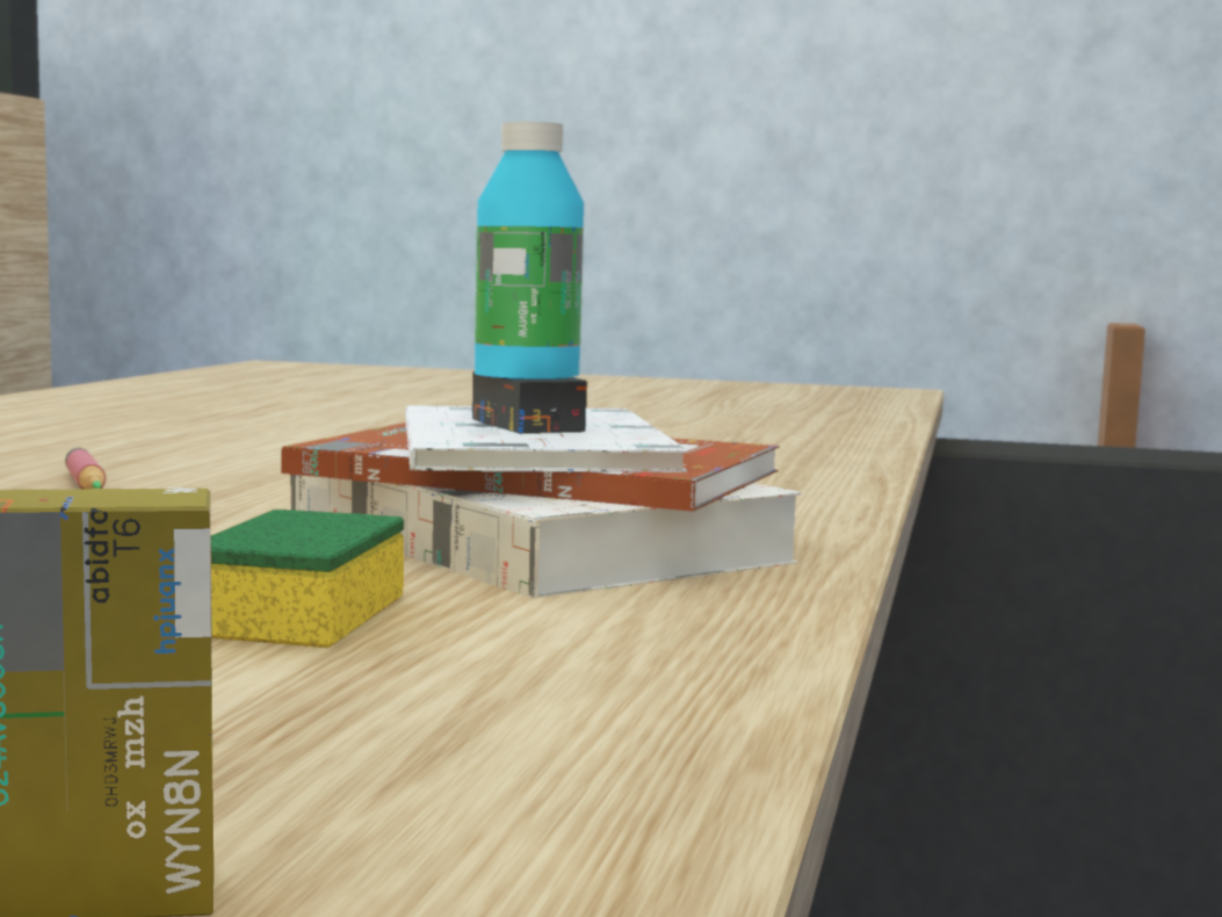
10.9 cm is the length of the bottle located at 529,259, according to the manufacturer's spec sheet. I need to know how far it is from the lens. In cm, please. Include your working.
Actual size = 10.9 cm (from the question)
Edge pixels: (526, 378), (532, 122)
Size in pixels = √((532 - 526)² + (378 - 122)²) = 256 px
Focal length ≈ 1540 px
Depth = focal length · actual size / size in pixels = 1540 · 10.9 / 256 = 65.6 cm
